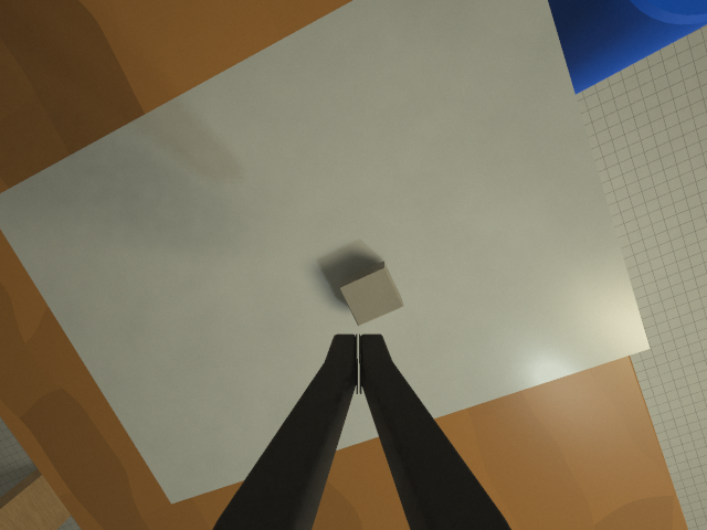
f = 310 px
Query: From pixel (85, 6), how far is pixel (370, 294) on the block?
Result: Roughly 270 mm
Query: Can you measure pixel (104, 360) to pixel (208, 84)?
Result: Roughly 235 mm
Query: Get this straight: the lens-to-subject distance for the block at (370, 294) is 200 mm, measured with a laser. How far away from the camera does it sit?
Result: 200 mm
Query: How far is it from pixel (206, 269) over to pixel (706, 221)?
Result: Roughly 1119 mm
